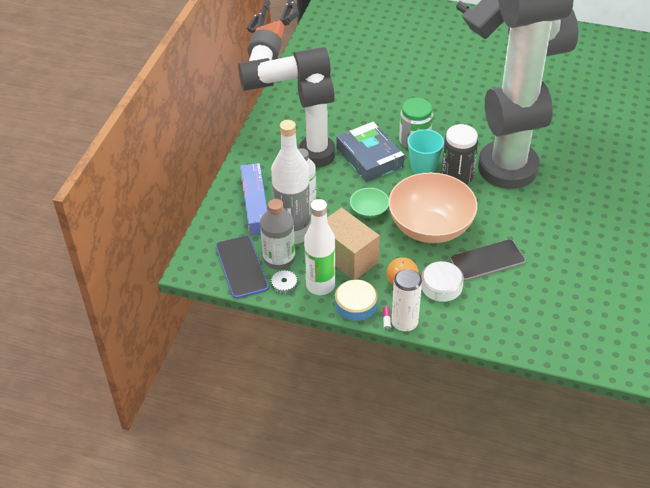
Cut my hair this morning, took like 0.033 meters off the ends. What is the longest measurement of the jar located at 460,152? 0.12 meters, roughly.
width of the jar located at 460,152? Probably around 0.07 meters.
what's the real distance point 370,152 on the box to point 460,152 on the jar They're about 0.22 meters apart.
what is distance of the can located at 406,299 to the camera 1.88 meters.
